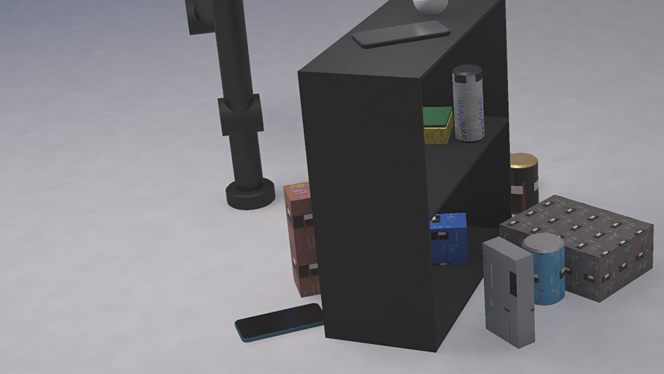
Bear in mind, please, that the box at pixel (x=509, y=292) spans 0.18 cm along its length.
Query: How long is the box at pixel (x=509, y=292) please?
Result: Roughly 0.18m. The 0.18 cm figure must have the wrong number or unit.
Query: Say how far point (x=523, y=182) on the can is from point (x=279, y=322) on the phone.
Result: approx. 0.61m
